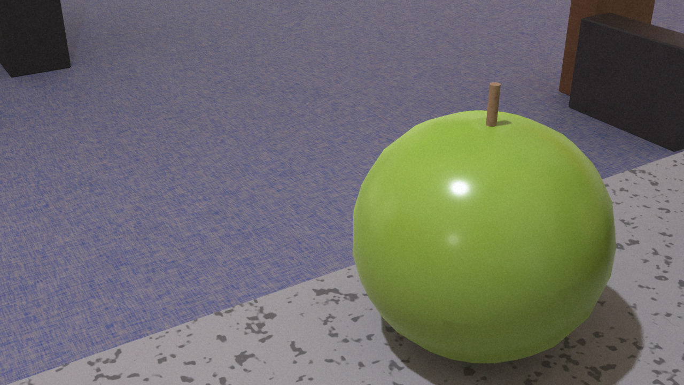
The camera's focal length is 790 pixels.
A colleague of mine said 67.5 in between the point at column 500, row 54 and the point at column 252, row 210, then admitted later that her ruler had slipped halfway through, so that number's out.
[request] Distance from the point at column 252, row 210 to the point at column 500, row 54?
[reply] 53.6 in
